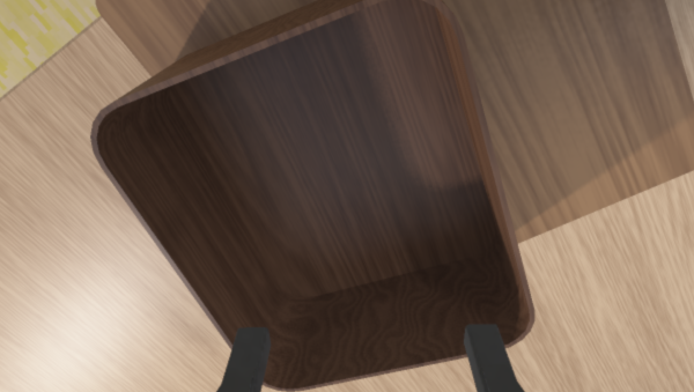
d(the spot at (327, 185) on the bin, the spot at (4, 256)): 27.5 centimeters.
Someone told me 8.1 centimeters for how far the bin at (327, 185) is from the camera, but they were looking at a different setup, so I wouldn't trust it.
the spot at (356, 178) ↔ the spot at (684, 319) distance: 28.3 centimeters.
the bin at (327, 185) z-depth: 30.9 centimeters.
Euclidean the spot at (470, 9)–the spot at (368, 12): 5.6 centimeters.
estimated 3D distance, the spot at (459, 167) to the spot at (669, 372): 27.6 centimeters.
